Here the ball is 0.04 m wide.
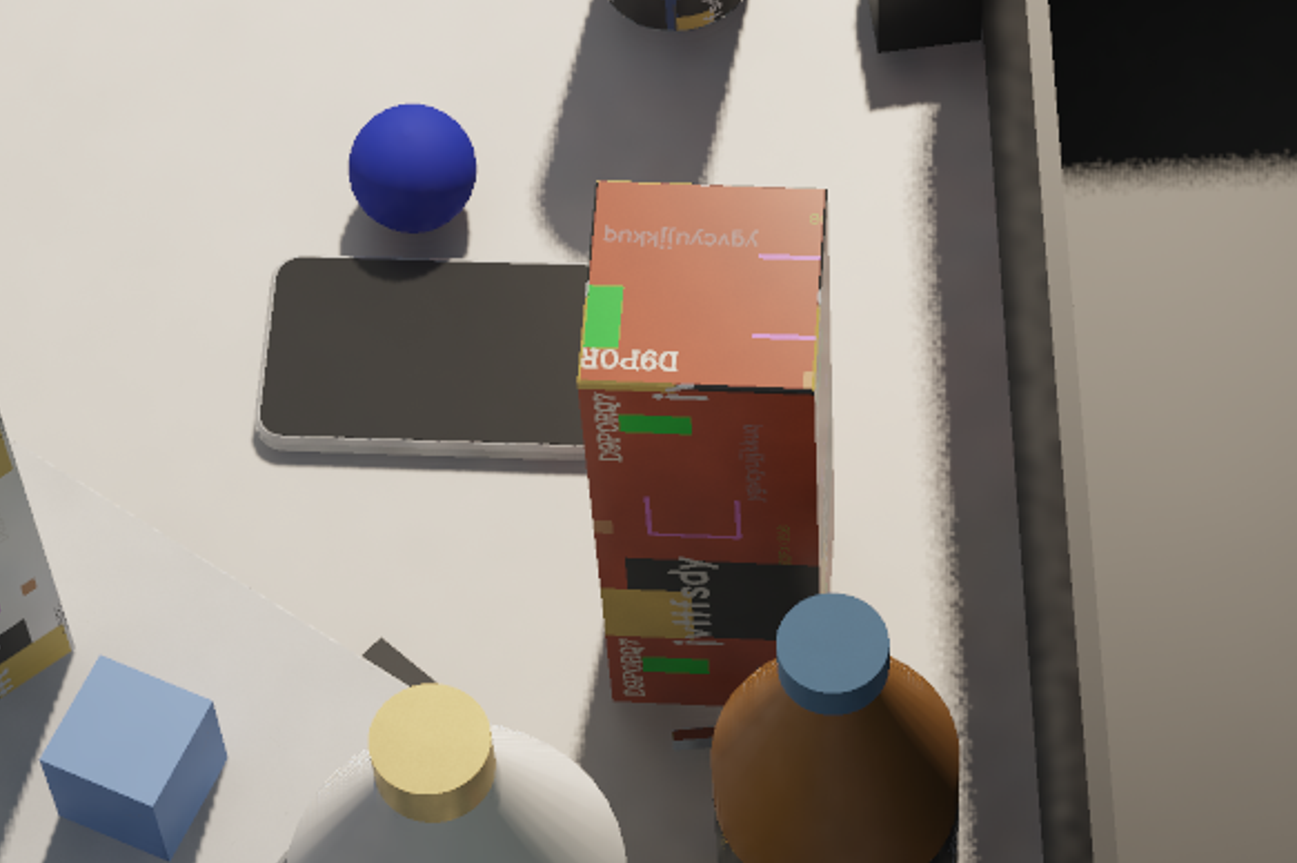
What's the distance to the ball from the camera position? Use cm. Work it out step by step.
True span ≈ 4.0 cm (your figure)
Opposite edges: (348, 169), (474, 169)
Span in pixels = 474 - 348 = 126 px
Focal length ≈ 4780 px
Depth = focal length · true span / span in pixels = 4780 · 4.0 / 126 = 151.7 cm
